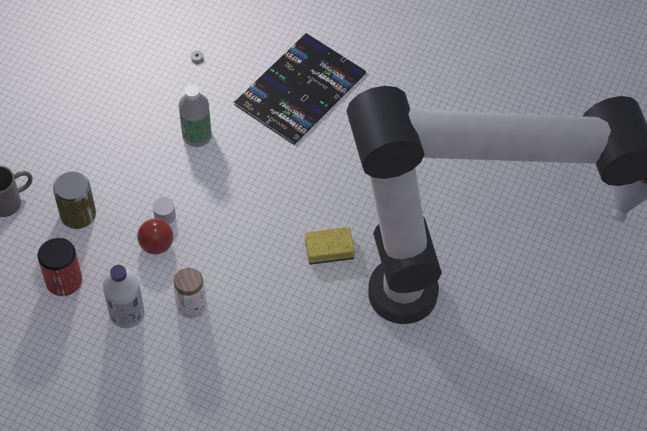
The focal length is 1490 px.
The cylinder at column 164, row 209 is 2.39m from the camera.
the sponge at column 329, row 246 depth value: 2.36m
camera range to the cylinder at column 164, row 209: 2.39m
